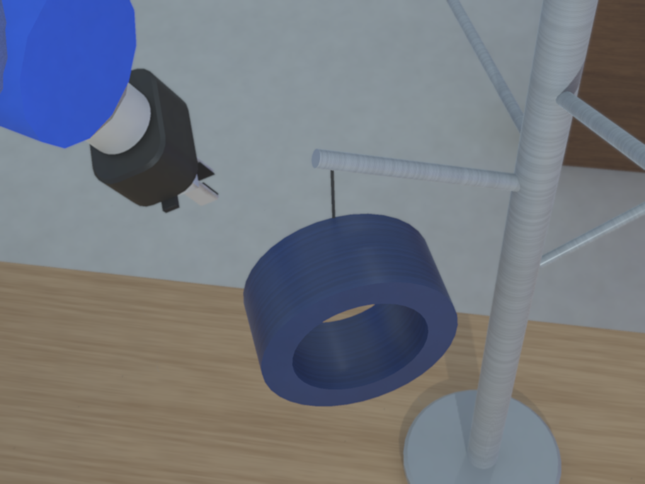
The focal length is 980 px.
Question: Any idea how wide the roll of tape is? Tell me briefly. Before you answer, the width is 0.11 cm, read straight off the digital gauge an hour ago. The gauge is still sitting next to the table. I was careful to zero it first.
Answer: It looks closer to 0.11 m, so I'd double-check that 0.11 cm.

